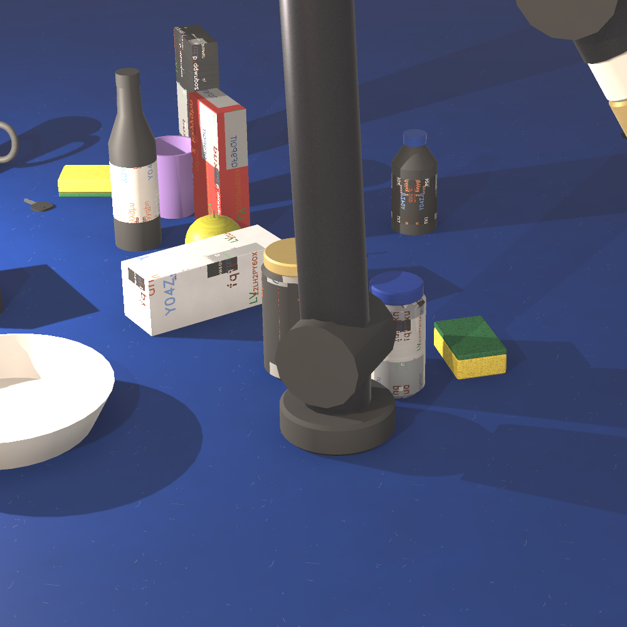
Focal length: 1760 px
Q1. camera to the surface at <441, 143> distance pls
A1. 8.5 feet

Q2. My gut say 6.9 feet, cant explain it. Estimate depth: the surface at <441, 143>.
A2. 8.5 feet

